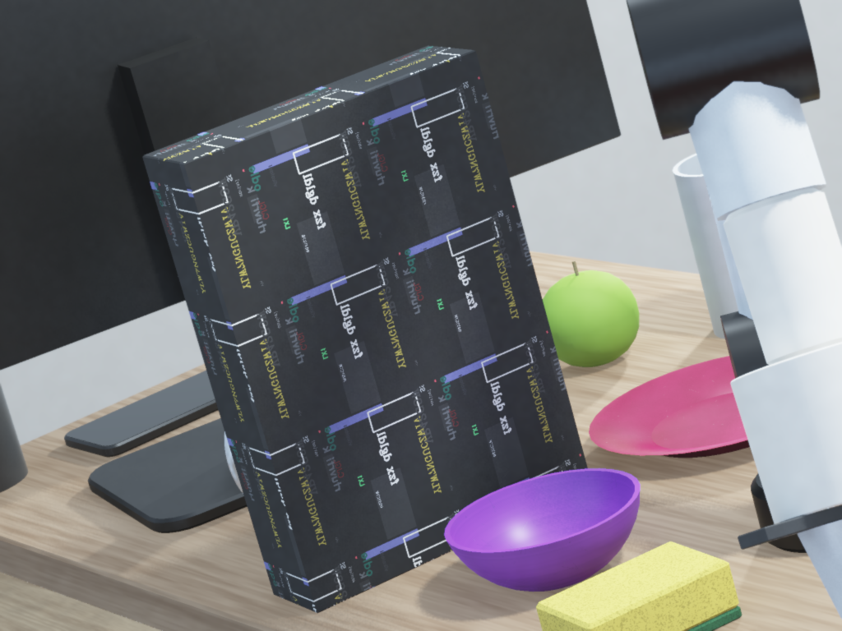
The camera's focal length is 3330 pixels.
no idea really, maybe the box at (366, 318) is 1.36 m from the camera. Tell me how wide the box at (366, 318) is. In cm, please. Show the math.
Distance ≈ 191.5 cm
Opposite edges: (208, 378), (537, 280)
Size in the image = √((537 − 208)² + (378 − 280)²) = 343 px
Actual size = distance × size in the image ÷ focal length = 191.5 × 343 ÷ 3330 = 19.7 cm
